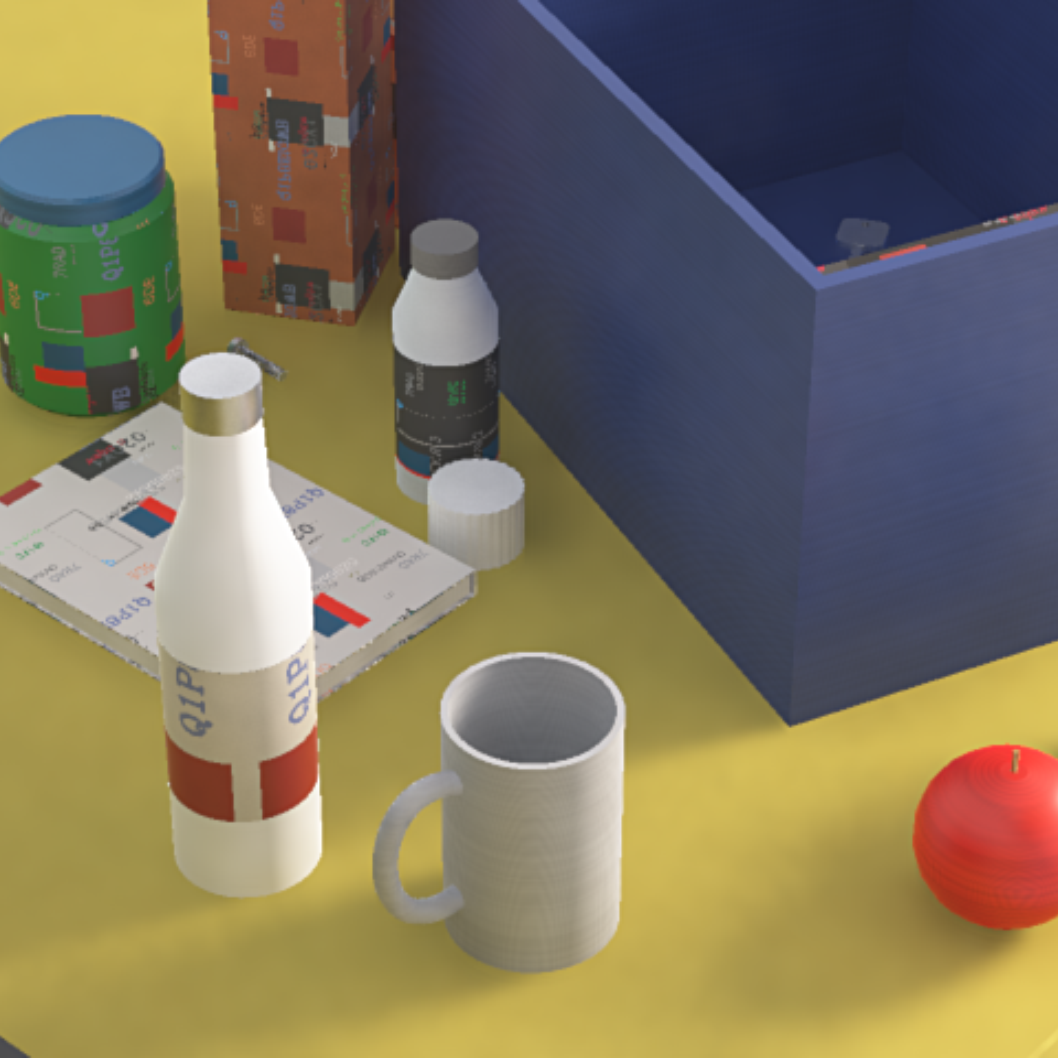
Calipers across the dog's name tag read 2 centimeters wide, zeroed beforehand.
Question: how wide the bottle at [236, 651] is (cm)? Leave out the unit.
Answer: 6

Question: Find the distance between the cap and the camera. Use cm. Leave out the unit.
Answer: 154

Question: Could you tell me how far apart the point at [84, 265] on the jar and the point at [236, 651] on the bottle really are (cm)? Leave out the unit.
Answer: 35

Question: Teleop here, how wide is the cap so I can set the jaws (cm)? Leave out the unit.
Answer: 4

